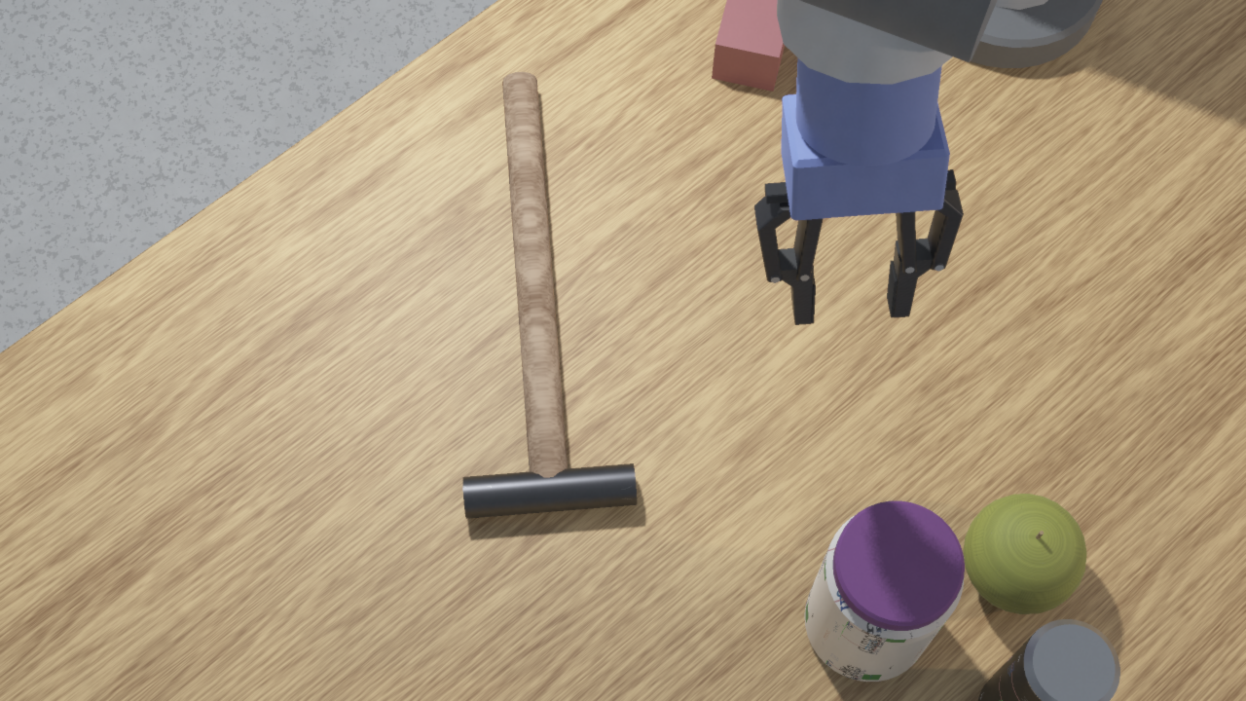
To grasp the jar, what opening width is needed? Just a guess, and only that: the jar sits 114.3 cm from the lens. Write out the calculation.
Depth ≈ 95.0 cm
Opposite edges: (823, 561), (945, 622)
Apparent size = √((945 - 823)² + (622 - 561)²) = 136 px
Focal length ≈ 1690 px
Actual size = depth · apparent size / focal length = 95.0 · 136 / 1690 = 7.6 cm
